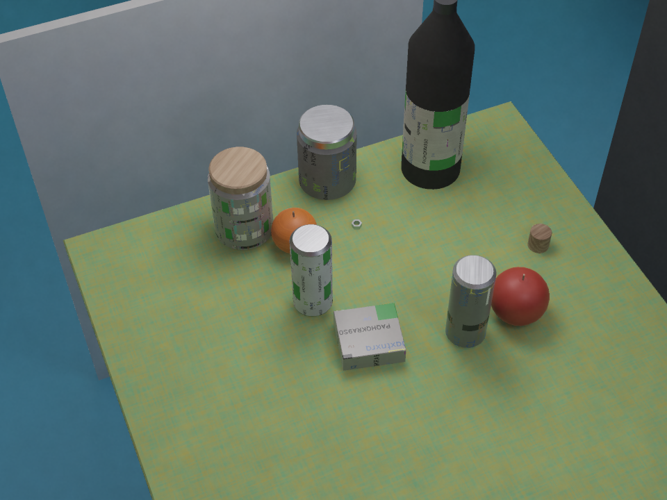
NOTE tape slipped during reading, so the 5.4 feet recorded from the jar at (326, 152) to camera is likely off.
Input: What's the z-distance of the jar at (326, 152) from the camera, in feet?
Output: Around 4.9 feet
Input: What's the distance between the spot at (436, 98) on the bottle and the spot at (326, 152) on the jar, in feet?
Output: Around 0.6 feet
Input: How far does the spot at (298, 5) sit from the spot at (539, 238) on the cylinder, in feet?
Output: Around 2 feet
